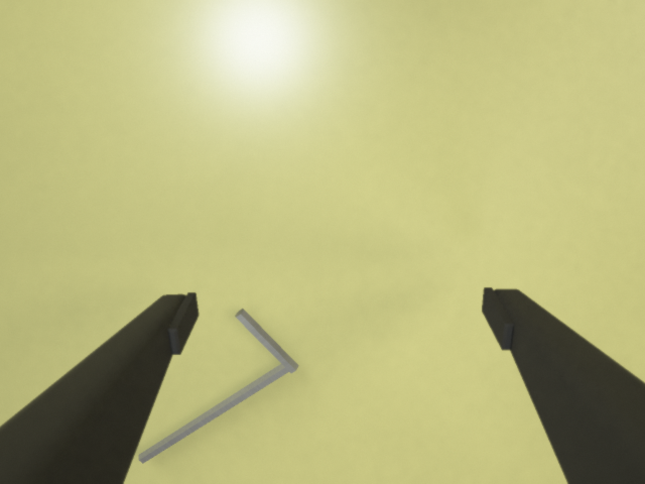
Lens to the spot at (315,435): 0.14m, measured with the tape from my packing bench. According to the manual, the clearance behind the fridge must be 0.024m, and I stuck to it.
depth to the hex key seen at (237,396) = 0.133m
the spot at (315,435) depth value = 0.14m
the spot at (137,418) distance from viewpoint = 0.076m
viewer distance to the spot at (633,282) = 0.117m
